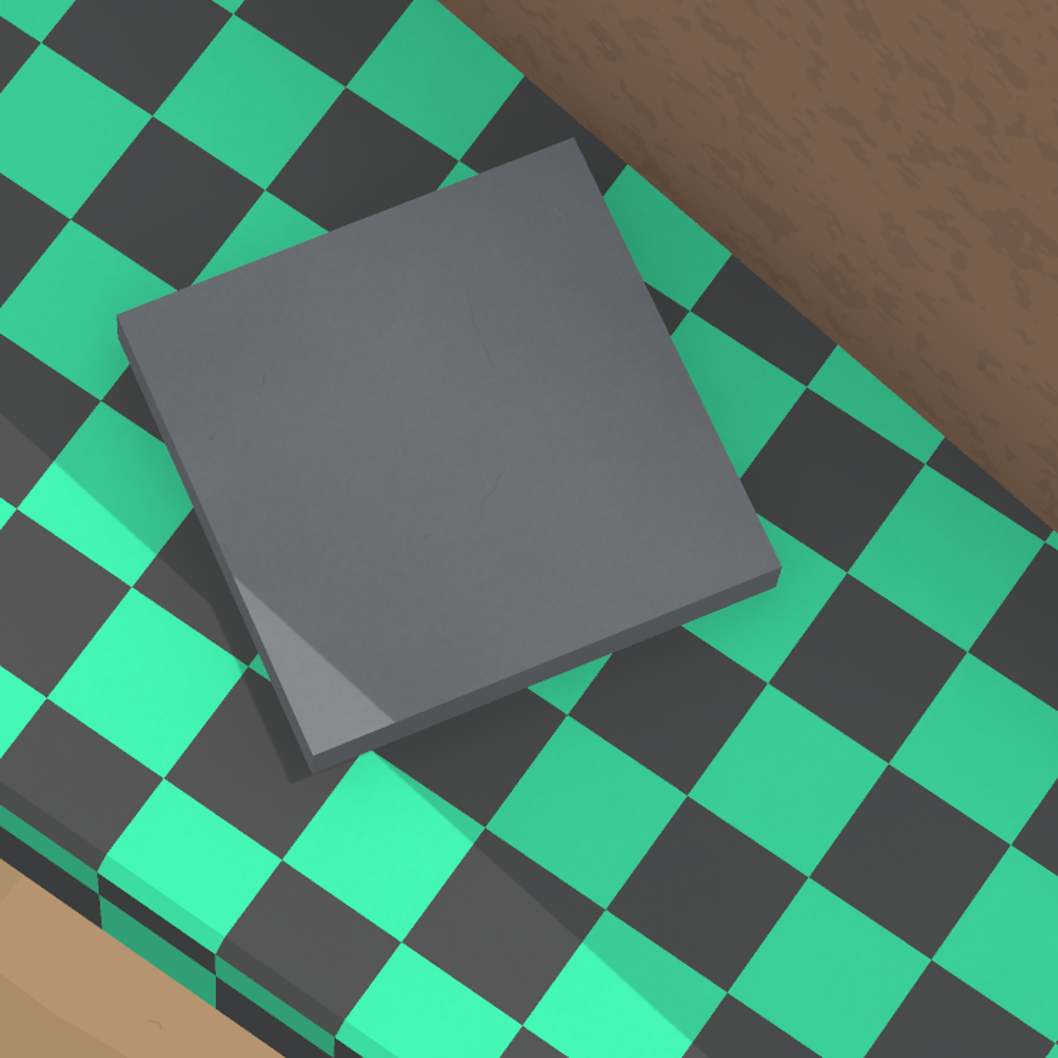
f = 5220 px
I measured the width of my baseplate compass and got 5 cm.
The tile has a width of 6 cm.
